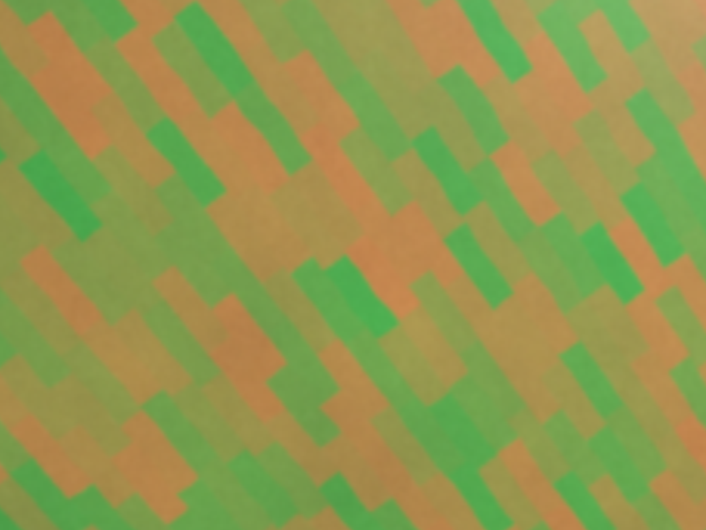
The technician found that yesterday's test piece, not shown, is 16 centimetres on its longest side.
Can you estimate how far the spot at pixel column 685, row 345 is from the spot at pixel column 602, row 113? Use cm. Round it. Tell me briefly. ~10 centimetres
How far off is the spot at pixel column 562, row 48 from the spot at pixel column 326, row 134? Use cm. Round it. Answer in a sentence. My estimate is 9 centimetres.
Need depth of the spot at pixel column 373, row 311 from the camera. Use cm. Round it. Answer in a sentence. It's roughly 44 centimetres from the lens.
